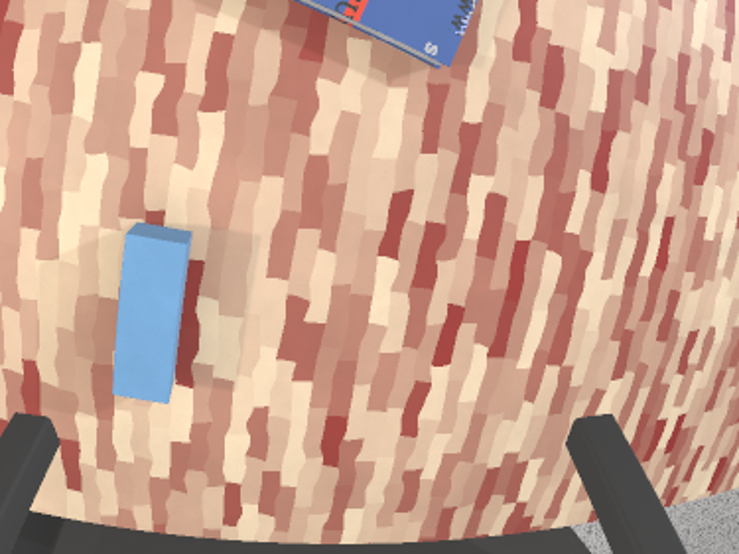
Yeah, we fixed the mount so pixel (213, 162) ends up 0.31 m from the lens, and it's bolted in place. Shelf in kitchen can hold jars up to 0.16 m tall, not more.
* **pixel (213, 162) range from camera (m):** 0.31
